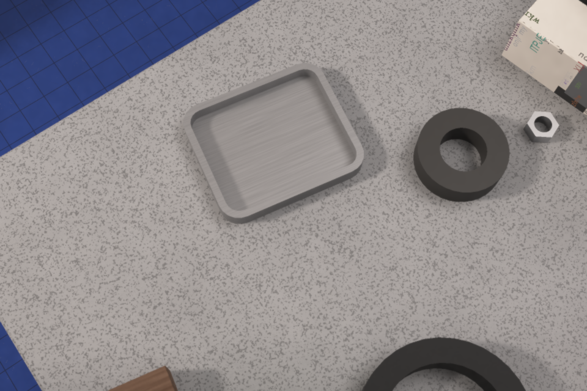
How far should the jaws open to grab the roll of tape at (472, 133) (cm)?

6.1 centimetres

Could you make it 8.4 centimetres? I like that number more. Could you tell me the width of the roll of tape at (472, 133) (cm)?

6.1 centimetres

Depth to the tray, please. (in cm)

56.7 centimetres

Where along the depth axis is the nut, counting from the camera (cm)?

57.3 centimetres

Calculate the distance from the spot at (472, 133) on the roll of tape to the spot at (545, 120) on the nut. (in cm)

5.7 centimetres

